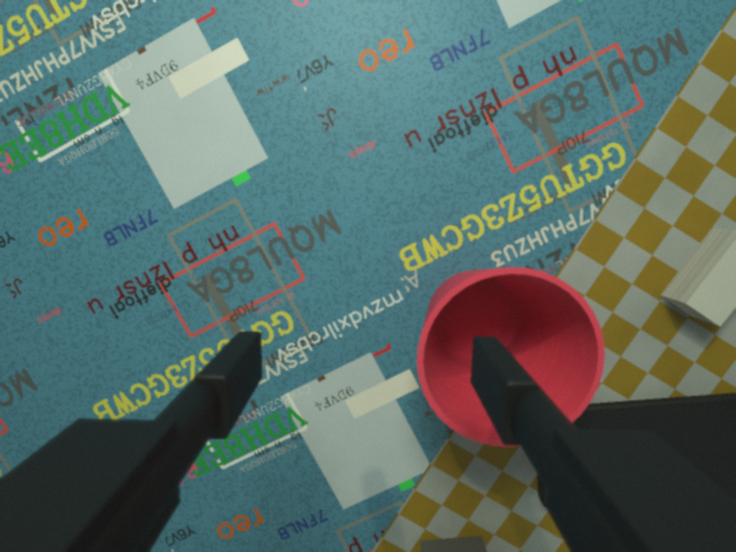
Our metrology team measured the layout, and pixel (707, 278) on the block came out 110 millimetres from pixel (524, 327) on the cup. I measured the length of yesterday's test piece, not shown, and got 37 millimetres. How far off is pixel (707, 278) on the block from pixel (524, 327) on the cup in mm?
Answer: 110 millimetres
